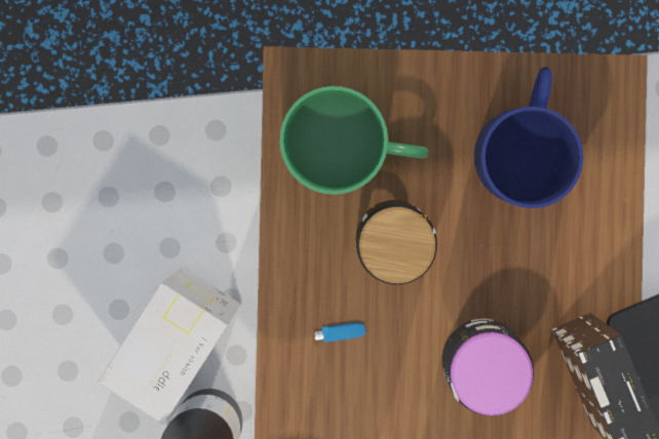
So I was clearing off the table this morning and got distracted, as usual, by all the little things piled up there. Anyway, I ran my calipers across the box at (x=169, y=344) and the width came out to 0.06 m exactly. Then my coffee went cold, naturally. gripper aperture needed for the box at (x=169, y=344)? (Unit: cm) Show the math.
Physical span = 6.0 cm (as stated)
So the width is 6.0 cm.
